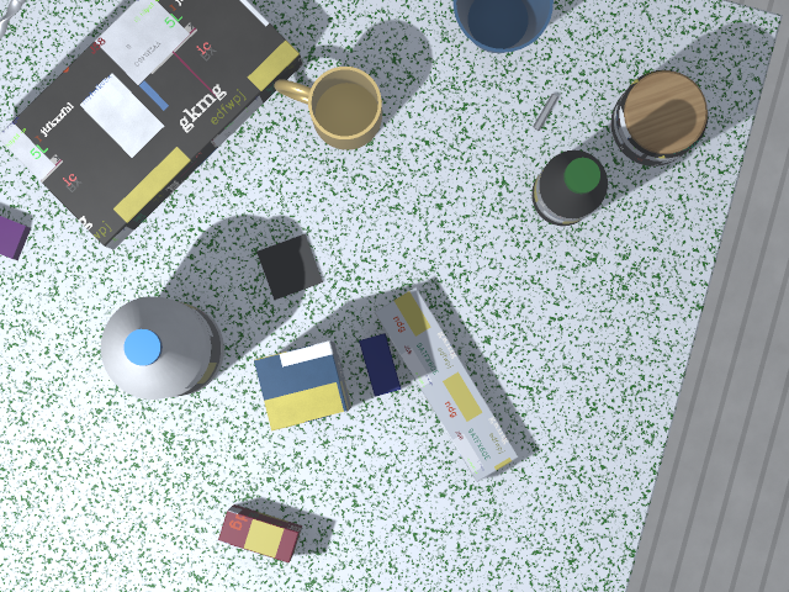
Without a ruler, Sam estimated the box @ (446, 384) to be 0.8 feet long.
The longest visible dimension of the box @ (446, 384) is 0.6 feet.
